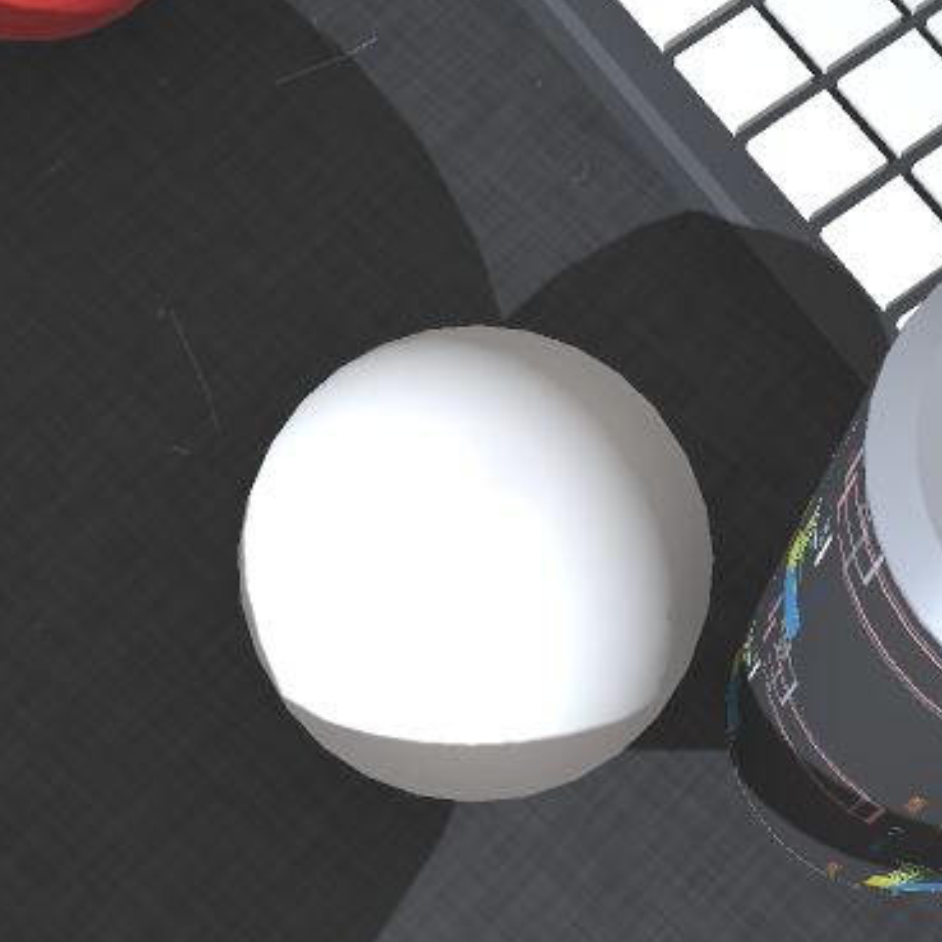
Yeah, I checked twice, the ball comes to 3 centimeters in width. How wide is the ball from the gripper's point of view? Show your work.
True size ≈ 3.0 cm (as stated)
Answer: 3.0 cm
